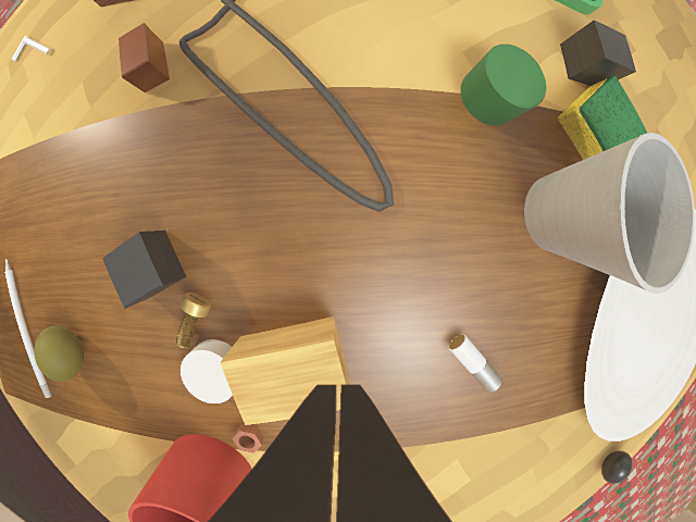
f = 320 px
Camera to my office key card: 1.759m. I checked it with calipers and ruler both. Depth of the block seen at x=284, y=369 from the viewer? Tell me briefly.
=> Relative to the camera, the block seen at x=284, y=369 sits at a depth of 0.16m.
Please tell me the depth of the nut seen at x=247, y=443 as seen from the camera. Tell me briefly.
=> The camera is separated from the nut seen at x=247, y=443 by 0.206m.
